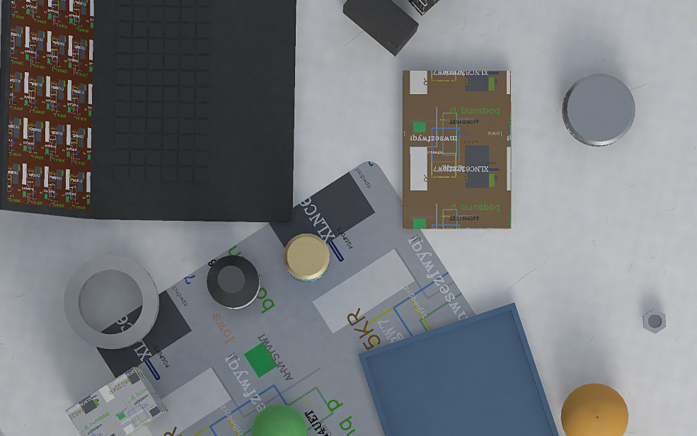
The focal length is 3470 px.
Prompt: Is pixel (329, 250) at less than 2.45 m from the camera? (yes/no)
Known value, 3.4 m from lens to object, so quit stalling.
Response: No.

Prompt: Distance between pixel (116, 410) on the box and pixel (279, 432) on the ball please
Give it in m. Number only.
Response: 0.18

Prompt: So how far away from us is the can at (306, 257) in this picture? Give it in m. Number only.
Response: 3.29

